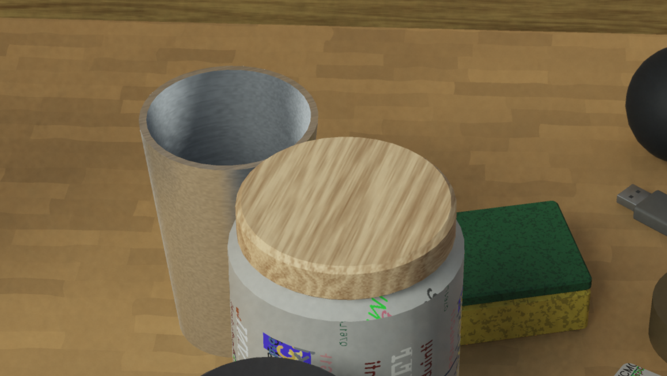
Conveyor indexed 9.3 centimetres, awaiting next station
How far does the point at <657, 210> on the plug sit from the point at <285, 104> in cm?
That's roughly 19.5 centimetres.
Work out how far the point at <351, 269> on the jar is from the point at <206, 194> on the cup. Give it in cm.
They're about 12.9 centimetres apart.
